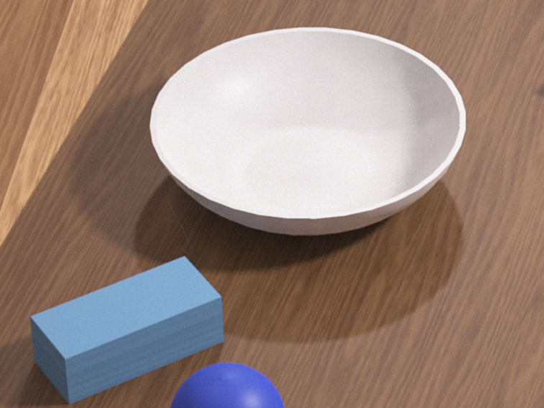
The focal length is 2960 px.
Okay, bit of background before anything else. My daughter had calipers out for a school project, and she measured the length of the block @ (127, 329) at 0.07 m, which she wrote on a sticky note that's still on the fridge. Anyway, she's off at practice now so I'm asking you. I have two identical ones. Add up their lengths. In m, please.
0.14 m

